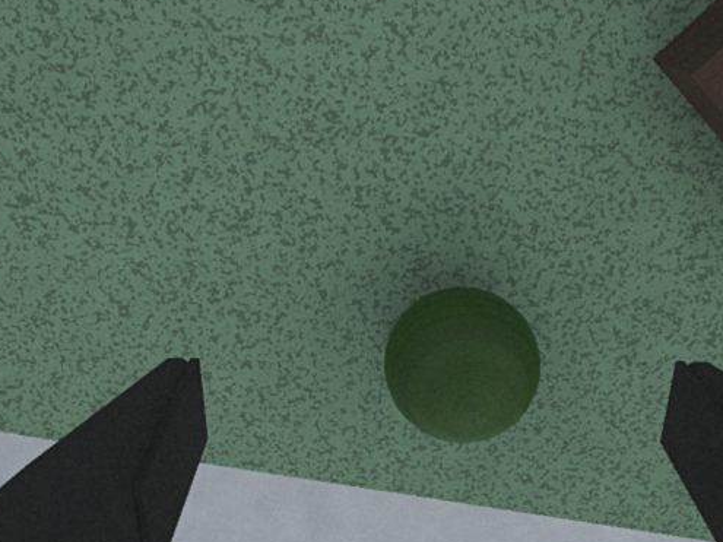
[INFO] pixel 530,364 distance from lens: 19.9 cm
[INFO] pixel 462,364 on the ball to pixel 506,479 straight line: 8.6 cm
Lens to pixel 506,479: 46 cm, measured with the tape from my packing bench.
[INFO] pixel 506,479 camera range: 46 cm
